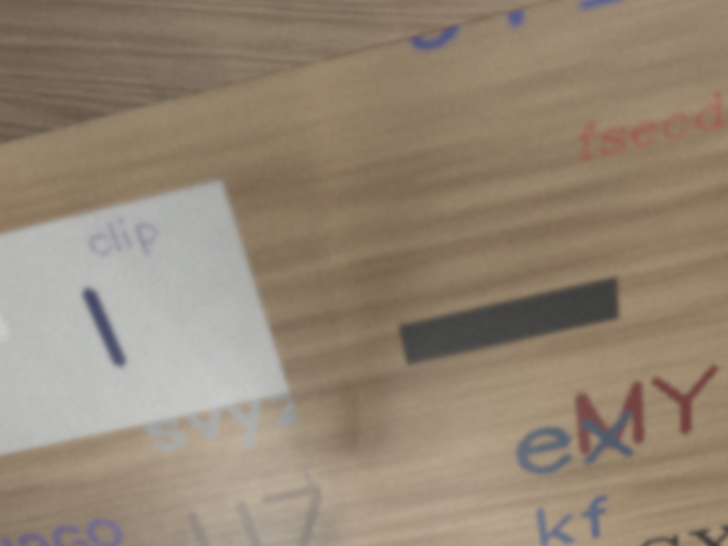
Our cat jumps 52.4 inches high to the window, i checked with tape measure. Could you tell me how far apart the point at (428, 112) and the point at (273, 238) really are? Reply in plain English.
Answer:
Straight line: 1 inch.
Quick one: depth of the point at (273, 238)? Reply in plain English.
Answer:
Around 3.9 inches.
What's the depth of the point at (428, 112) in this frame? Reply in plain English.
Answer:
I'd say 3.6 inches.
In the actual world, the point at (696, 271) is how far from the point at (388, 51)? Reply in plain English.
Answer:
My estimate is 2 inches.
